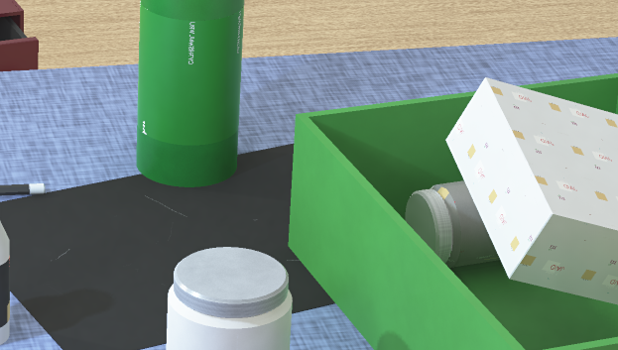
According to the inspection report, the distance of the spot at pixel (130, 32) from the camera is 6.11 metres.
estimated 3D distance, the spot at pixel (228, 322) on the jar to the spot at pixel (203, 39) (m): 0.52
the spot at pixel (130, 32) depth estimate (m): 6.11
